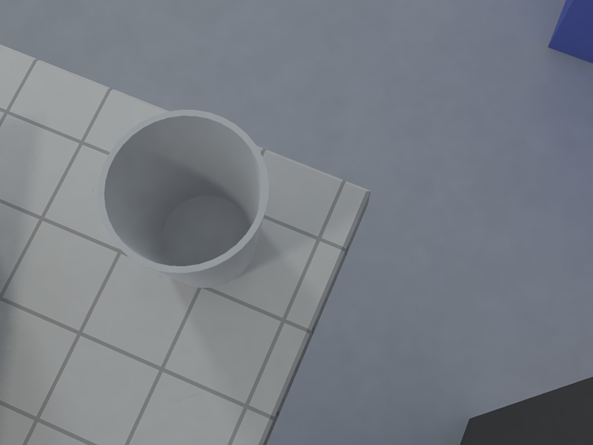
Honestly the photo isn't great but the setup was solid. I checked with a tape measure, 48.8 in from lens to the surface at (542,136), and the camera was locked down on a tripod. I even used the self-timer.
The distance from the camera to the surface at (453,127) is 49.1 in.
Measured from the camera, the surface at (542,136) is 48.8 in away.
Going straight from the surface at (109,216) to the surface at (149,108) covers 4.2 in.
